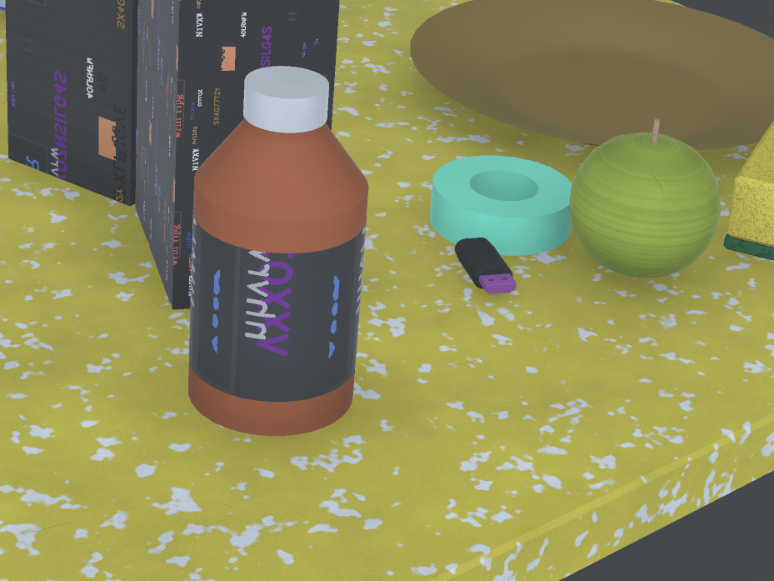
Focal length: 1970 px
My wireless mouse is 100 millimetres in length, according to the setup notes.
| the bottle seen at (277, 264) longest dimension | 137 millimetres |
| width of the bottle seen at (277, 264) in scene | 62 millimetres |
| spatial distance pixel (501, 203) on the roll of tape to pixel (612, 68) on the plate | 224 millimetres |
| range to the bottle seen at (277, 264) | 701 millimetres |
